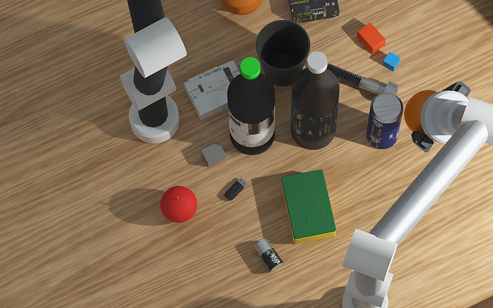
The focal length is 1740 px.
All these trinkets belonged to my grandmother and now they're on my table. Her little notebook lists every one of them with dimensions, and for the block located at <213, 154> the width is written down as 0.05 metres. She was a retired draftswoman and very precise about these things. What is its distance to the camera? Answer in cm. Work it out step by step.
True size = 5.0 cm (as stated)
Endpoints: (203, 159), (222, 149)
Size in pixels = √((222 - 203)² + (159 - 149)²) = 21 px
Depth = focal length · true size / size in pixels = 1740 · 5.0 / 21 = 414.3 cm
